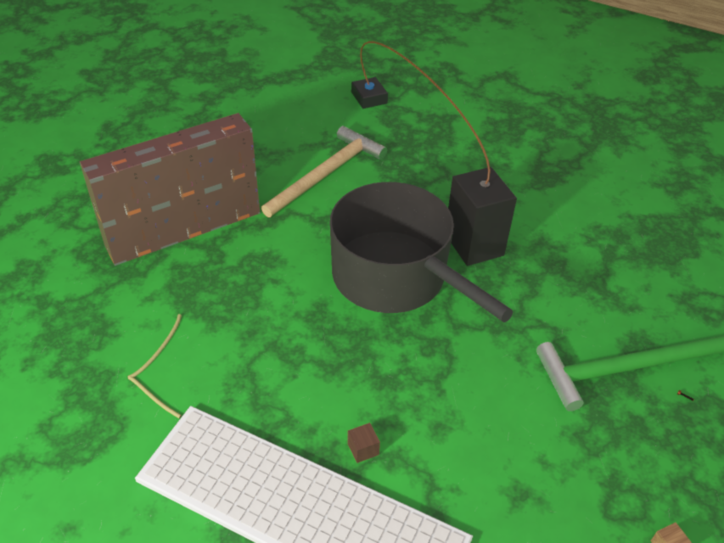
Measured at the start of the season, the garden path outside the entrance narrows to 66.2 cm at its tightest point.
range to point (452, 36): 188.8 cm
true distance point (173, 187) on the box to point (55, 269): 25.5 cm
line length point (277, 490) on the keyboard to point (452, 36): 126.9 cm
